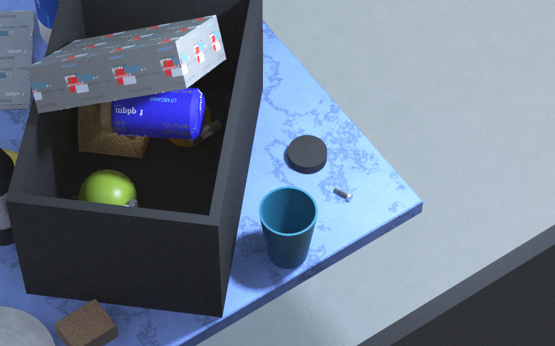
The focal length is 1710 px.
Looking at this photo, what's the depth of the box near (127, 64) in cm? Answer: 206 cm
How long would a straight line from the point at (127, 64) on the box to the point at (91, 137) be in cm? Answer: 29 cm
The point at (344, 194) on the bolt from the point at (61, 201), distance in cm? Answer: 44 cm
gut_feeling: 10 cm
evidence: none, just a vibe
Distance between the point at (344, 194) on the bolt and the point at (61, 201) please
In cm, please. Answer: 44 cm
